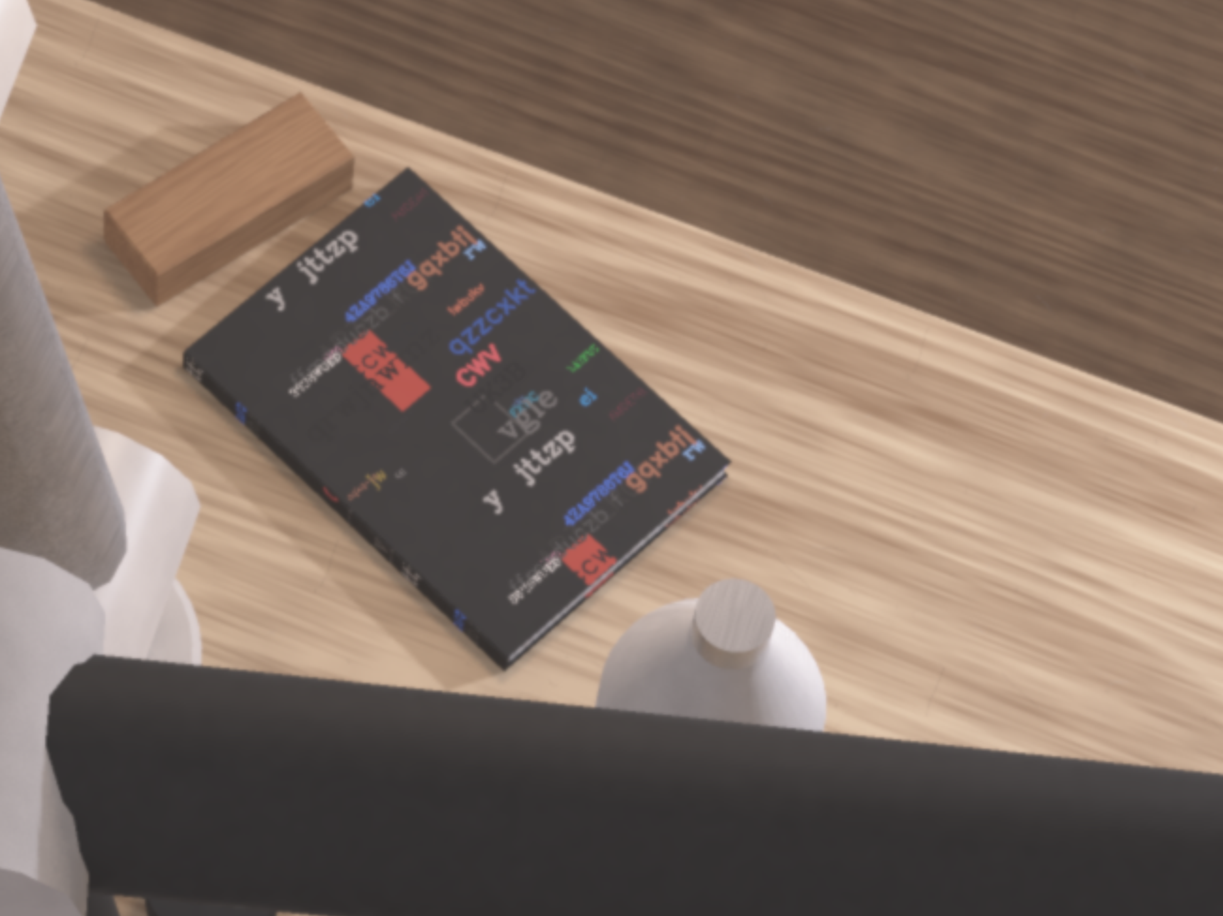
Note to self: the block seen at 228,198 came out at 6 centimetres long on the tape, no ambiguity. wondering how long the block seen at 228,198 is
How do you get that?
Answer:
Real span = 6.0 cm (from the question)
So the length is 6.0 cm.
